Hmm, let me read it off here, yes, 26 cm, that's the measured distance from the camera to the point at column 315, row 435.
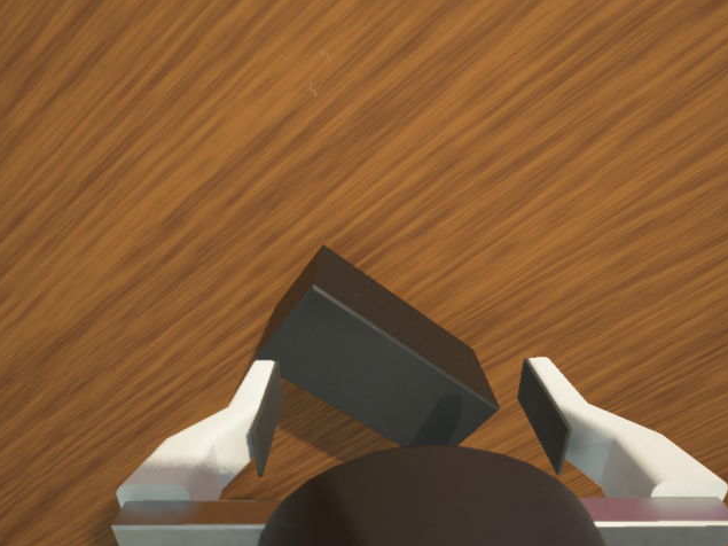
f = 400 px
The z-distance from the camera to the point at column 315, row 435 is 26 cm.
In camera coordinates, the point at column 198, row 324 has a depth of 23 cm.
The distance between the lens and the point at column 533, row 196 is 20 cm.
